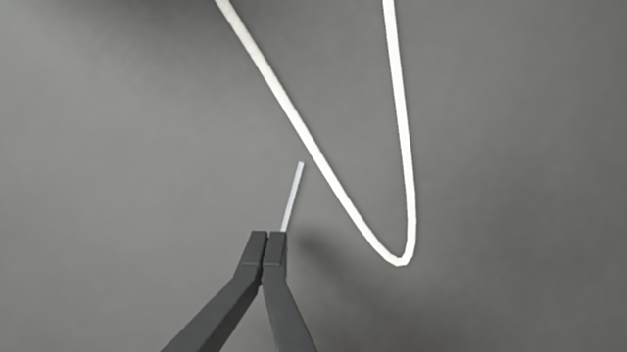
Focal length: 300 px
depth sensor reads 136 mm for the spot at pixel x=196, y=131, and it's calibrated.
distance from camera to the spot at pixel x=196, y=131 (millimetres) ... 136
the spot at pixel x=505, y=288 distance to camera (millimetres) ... 209
